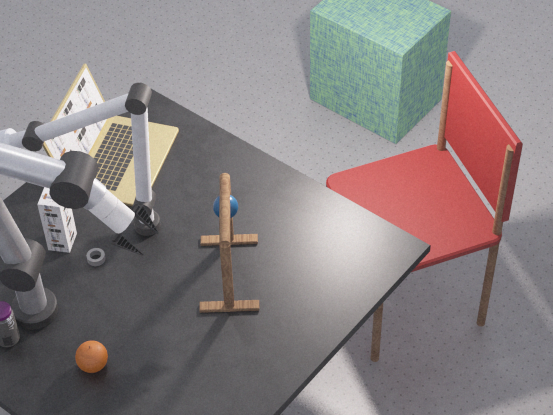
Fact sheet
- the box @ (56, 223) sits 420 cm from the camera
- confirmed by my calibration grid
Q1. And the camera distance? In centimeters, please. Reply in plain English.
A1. Based on your figure, 420 centimeters.

